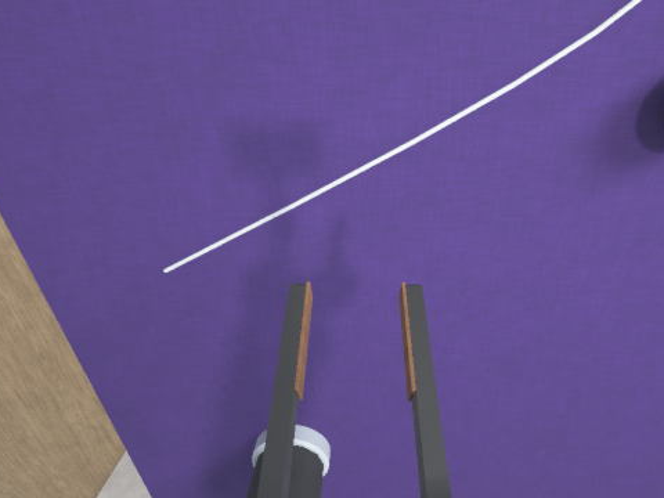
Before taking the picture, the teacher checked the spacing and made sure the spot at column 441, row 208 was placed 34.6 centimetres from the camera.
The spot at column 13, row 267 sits 155.9 centimetres from the camera.
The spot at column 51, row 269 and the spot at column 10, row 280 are 157.2 centimetres apart.
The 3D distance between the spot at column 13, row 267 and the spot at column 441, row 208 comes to 188.5 centimetres.
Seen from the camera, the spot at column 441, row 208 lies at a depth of 34.6 centimetres.
